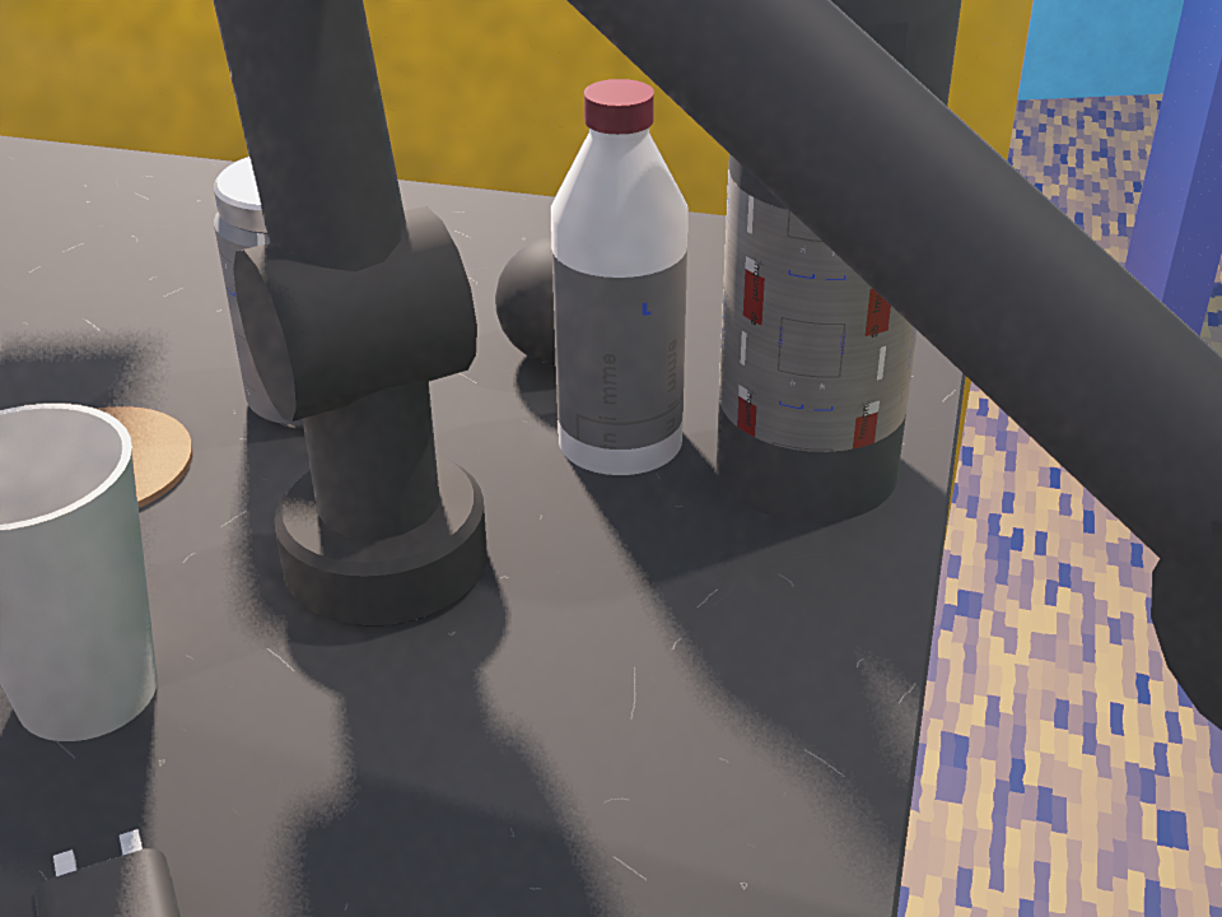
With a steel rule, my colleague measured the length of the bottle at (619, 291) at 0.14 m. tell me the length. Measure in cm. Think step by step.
Actual span = 14.0 cm (from the question)
So the length is 14.0 cm.
